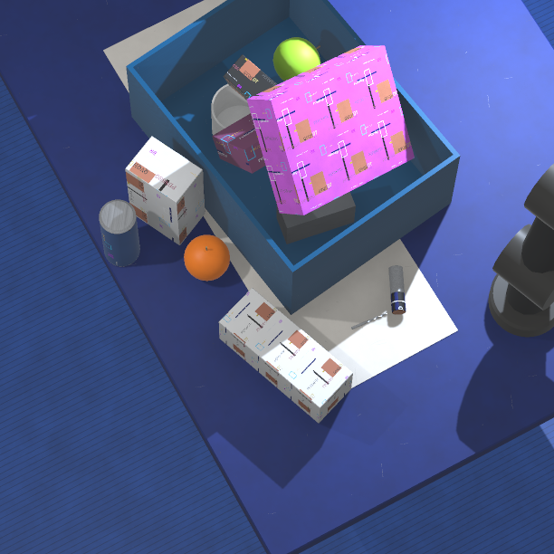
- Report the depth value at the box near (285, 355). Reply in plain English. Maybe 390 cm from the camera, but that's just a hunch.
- I'd estimate 335 cm.
